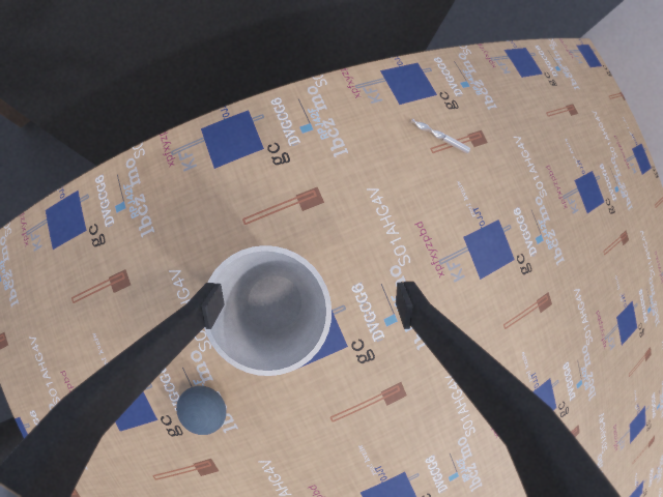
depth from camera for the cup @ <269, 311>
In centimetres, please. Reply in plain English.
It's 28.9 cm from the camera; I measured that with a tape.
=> According to the information above, 28.9 cm.
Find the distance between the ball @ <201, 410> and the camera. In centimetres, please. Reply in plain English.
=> Depth: 23.6 cm.
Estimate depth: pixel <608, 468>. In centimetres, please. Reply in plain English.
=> It's 32 cm away.
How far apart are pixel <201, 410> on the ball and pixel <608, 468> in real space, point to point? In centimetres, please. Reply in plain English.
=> Straight line: 59.7 cm.
